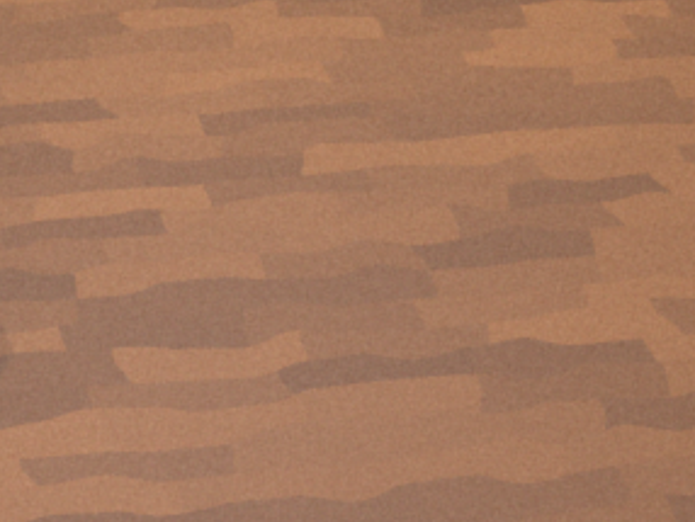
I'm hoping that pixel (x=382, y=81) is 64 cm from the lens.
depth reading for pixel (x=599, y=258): 92.1 cm.
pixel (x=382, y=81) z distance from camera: 104.1 cm.
